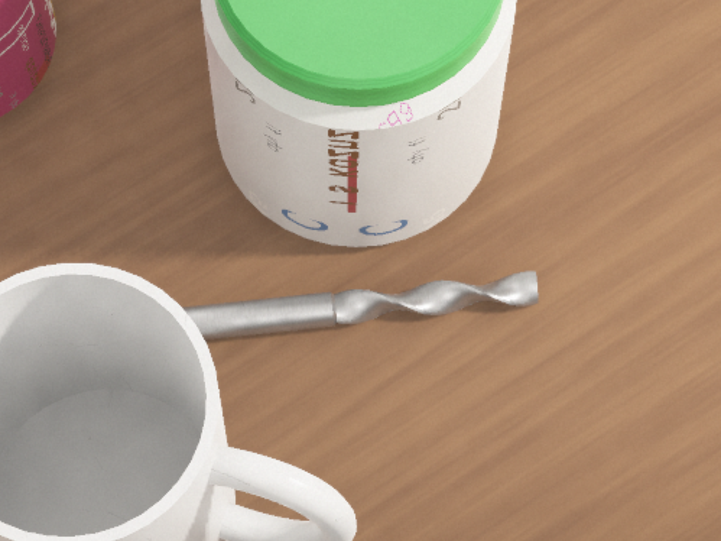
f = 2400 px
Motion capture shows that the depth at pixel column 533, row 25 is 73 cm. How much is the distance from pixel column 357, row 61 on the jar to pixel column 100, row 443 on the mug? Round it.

15 cm

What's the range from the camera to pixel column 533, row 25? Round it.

73 cm

